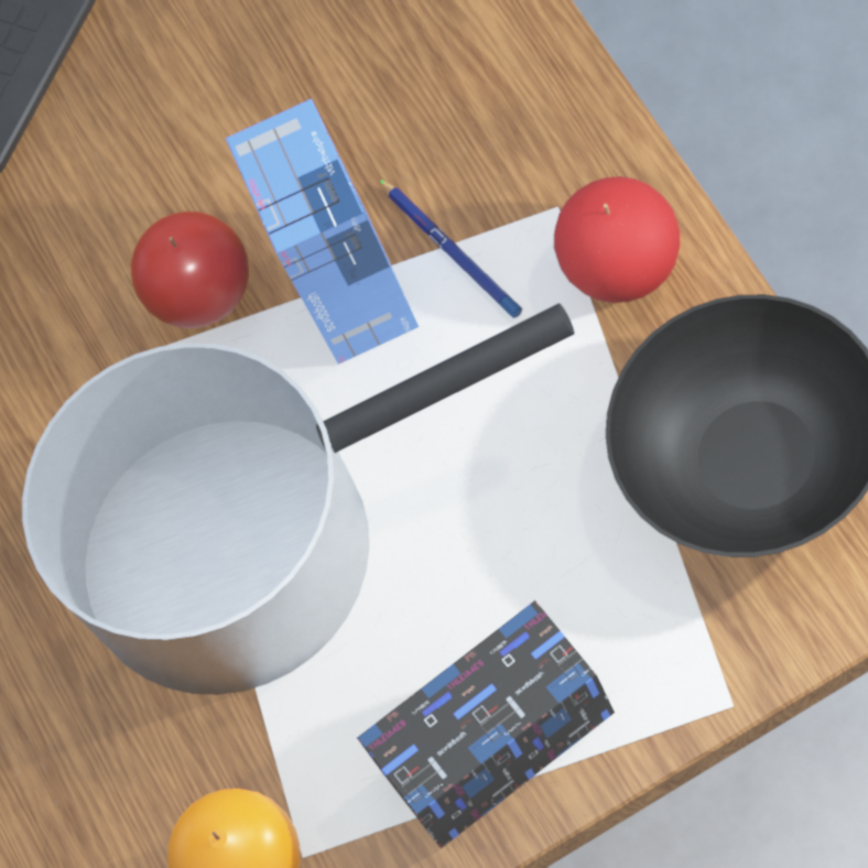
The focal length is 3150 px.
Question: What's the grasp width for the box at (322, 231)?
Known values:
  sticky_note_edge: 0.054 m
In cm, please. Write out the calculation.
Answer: Distance from the camera: about 196.0 cm
Endpoints: (276, 253), (365, 212)
Apparent size = sqrt((365 - 276)^2 + (253 - 212)^2) = 98 px
True size = distance from the camera * apparent size / focal length = 196.0 * 98 / 3150 = 6.1 cm
